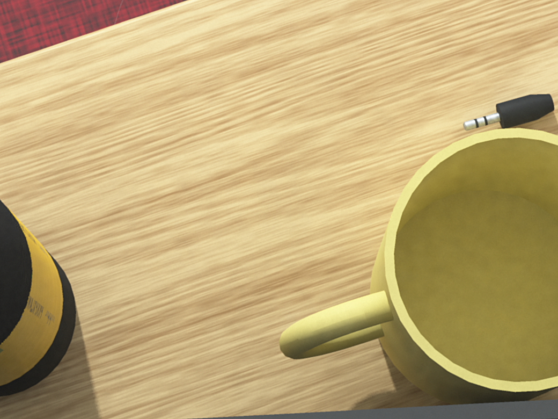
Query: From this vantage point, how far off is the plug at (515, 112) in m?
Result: 0.657 m
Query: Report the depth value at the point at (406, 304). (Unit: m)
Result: 0.651 m
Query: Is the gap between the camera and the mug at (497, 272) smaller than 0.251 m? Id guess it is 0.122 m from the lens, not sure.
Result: no
